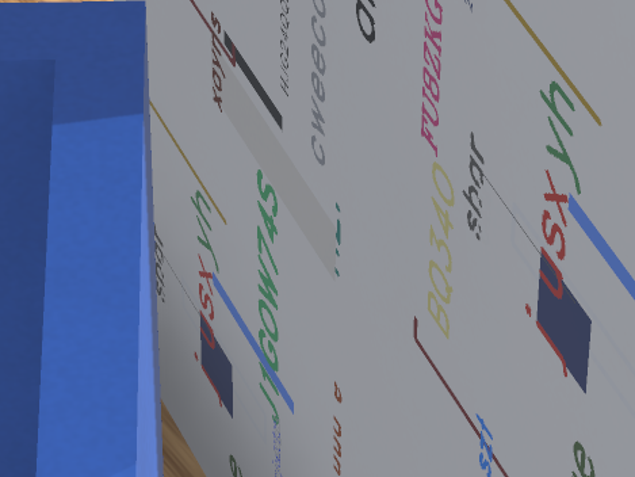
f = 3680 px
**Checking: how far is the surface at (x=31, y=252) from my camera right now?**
30.9 cm.

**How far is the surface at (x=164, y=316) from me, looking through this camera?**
Around 48.8 cm.

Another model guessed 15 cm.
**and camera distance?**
Roughly 48.8 cm from the viewpoint.

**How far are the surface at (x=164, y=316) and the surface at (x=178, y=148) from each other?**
Just about 3.6 cm.

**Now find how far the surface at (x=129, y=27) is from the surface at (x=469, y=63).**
Estimated: 6.6 cm.

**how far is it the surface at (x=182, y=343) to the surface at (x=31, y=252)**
Around 17.5 cm.

